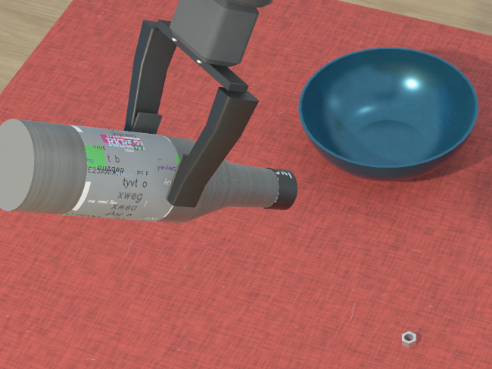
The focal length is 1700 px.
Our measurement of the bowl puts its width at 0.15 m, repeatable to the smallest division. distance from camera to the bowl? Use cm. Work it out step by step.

Physical size = 15.0 cm (as stated)
Edge pixels: (299, 114), (477, 114)
Apparent size = 477 − 299 = 178 px
Depth = focal length × physical size / apparent size = 1700 × 15.0 / 178 = 143.3 cm
